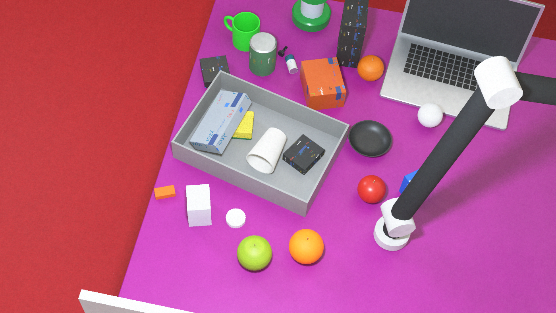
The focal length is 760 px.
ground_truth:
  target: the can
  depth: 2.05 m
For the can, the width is 0.07 m.
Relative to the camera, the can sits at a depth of 2.05 m.
